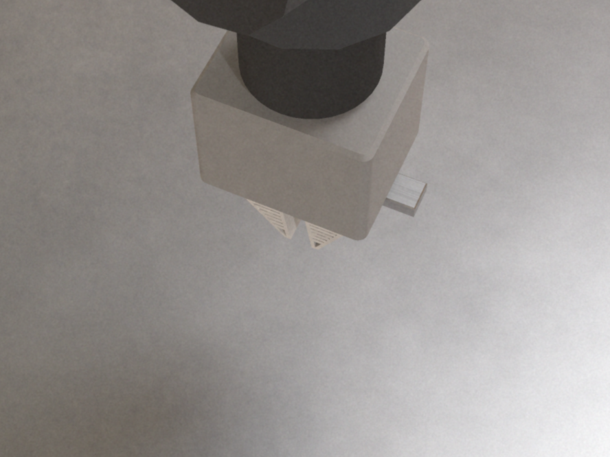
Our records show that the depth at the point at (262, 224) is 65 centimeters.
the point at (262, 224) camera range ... 65 centimeters
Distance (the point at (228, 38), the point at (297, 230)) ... 19.6 centimeters
